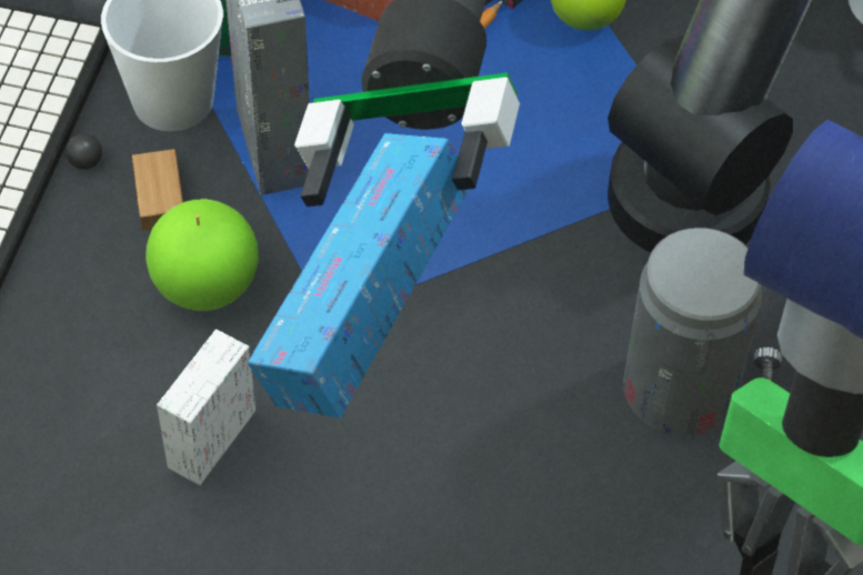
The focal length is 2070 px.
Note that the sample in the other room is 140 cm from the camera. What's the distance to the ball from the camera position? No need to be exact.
157 cm
